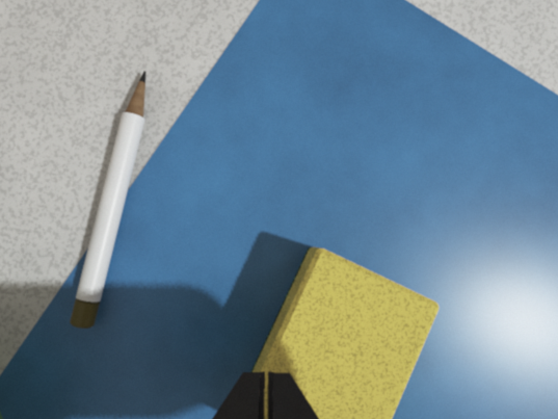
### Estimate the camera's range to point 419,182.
21.2 centimeters

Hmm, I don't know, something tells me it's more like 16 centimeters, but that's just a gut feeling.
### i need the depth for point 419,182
21.2 centimeters

